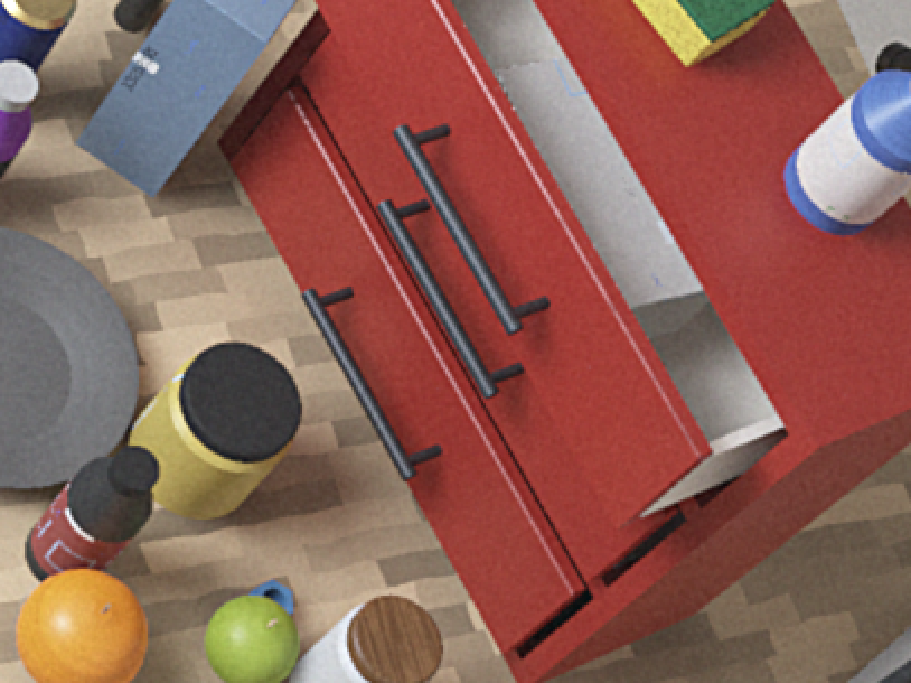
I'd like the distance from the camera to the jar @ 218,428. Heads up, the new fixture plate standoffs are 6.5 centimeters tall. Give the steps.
Actual size ≈ 11.8 cm
Opposite edges: (155, 494), (278, 361)
Apparent size = √((278 − 155)² + (494 − 361)²) = 181 px
Focal length ≈ 3520 px
Distance = focal length × actual size ÷ apparent size = 3520 × 11.8 ÷ 181 = 229.5 cm
